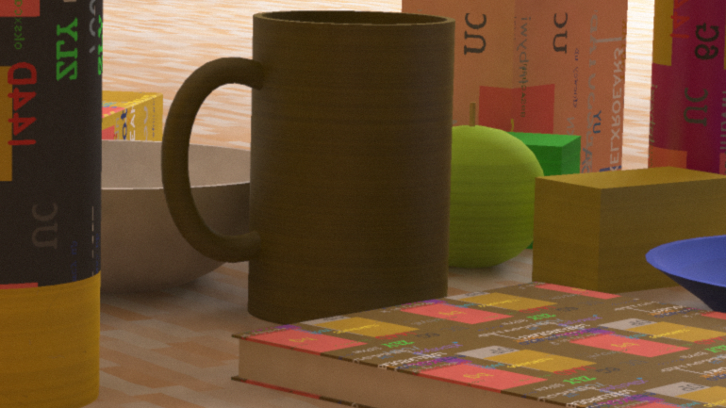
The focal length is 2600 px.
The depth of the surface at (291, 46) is 93.1 cm.
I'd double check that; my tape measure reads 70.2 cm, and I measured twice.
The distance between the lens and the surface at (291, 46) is 70.2 cm.
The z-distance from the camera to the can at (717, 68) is 82.1 cm.
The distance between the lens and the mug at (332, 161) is 70.1 cm.
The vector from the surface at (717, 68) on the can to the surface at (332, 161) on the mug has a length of 17.2 cm.
